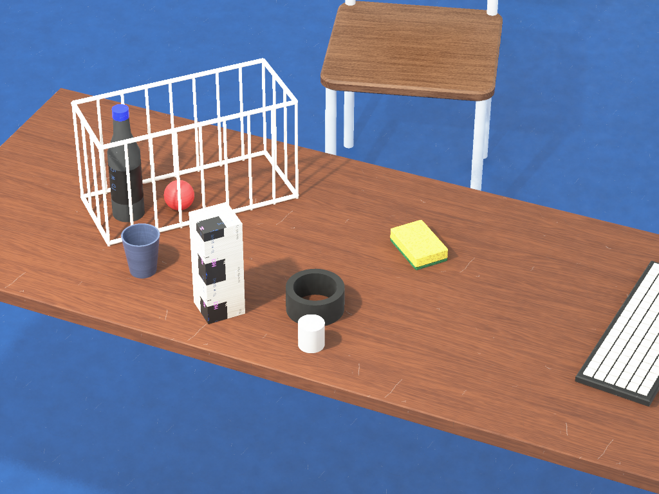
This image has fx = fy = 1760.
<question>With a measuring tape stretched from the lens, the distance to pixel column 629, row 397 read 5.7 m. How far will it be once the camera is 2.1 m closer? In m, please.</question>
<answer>3.6</answer>
